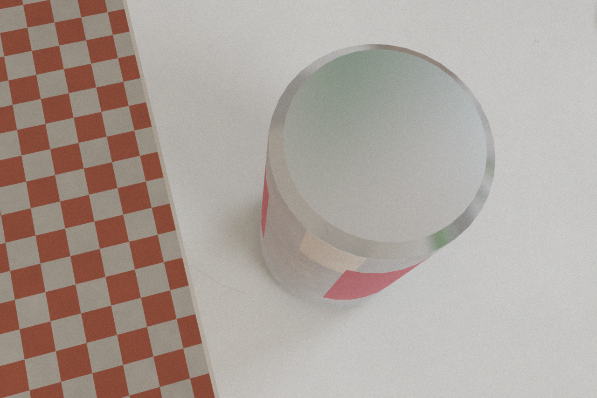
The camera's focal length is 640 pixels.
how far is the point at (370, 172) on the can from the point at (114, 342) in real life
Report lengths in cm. 100.9
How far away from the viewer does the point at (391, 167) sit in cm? 17.9
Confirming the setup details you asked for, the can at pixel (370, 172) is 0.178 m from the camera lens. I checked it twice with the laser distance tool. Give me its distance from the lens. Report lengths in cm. 17.8
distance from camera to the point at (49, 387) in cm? 106.7
